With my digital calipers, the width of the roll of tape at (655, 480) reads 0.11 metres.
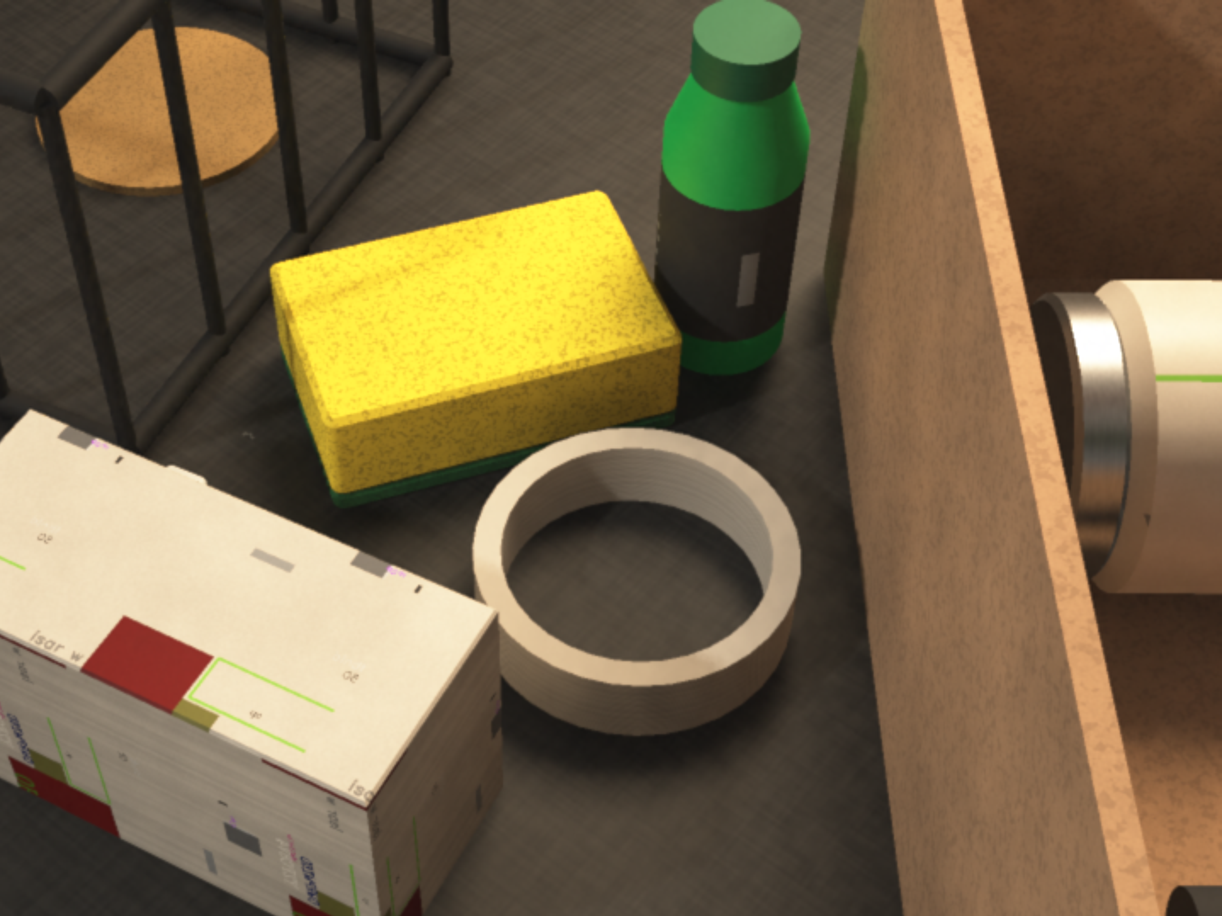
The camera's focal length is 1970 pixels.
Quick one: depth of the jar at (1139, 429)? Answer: 0.628 metres
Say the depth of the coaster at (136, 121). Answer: 0.862 metres
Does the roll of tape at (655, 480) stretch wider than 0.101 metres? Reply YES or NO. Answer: YES
